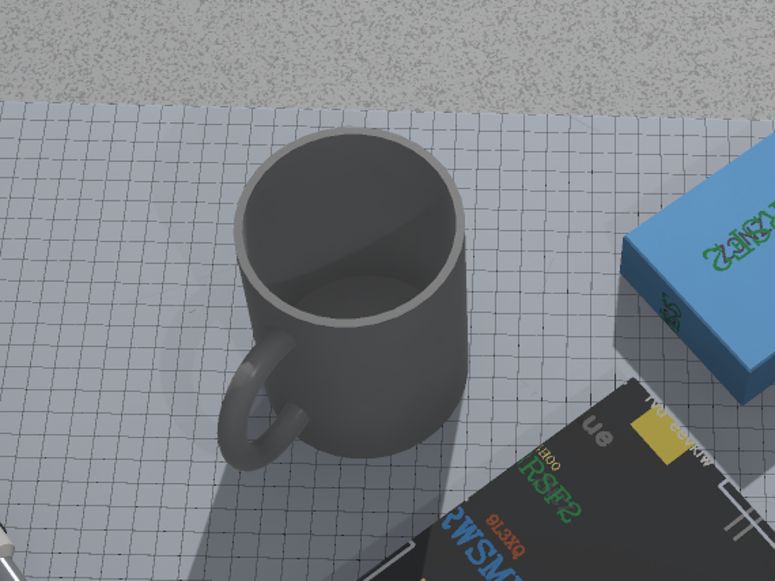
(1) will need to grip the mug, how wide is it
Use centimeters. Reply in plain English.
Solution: Measured across, the mug comes to 7.5 cm.
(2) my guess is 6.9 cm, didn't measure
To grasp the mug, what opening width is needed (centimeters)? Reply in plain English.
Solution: The true width of the mug is 7.5 cm.
